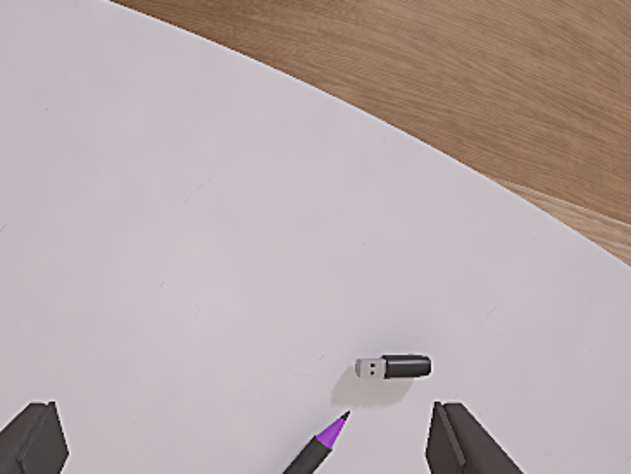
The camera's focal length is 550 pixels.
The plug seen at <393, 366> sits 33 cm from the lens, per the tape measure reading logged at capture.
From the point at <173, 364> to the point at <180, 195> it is 10 cm.
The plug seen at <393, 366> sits 33 cm from the camera.
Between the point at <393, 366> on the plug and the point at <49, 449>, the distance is 22.2 cm.
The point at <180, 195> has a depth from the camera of 31.3 cm.
